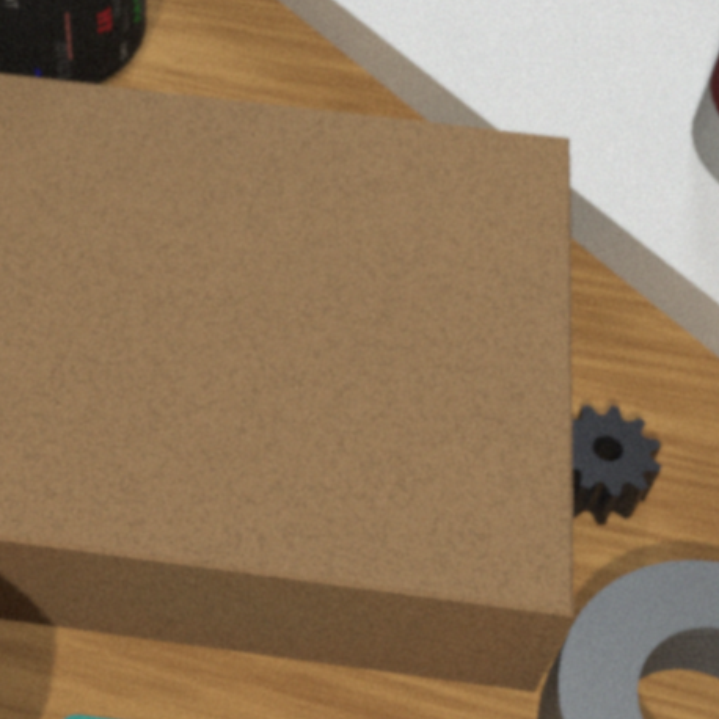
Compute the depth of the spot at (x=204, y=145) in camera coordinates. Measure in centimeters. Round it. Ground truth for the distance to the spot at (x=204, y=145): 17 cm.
17 cm
